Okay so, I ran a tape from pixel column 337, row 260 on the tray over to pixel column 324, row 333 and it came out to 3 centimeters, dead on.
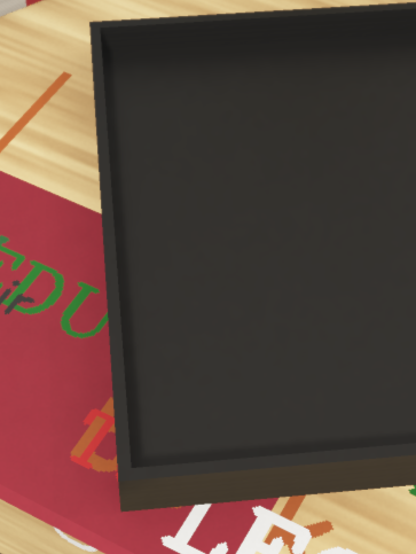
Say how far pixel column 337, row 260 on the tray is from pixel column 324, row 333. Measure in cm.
3 centimeters
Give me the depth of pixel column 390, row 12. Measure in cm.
51.6 centimeters
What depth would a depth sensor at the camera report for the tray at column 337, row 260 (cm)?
45.4 centimeters
